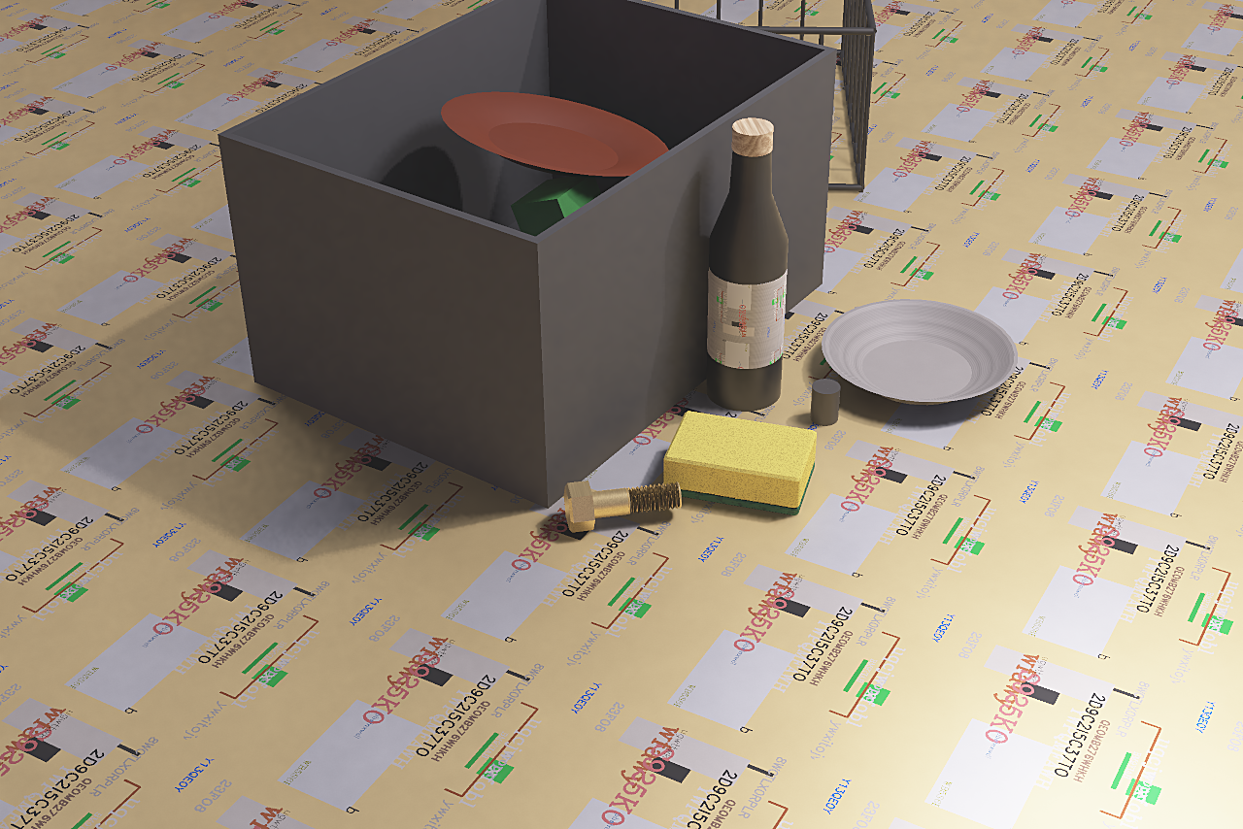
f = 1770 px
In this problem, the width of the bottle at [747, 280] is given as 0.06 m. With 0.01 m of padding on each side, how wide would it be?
0.08 m

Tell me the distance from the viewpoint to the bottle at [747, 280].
about 1.37 m

